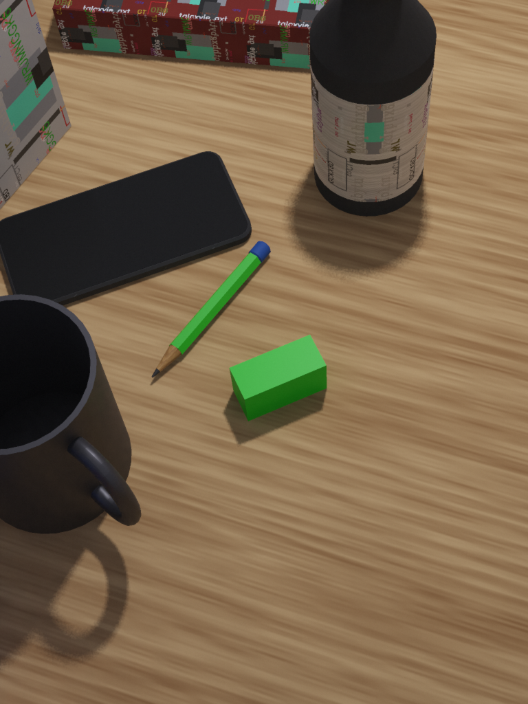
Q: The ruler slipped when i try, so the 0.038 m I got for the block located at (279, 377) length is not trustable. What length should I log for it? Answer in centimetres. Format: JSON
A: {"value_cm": 5.2}
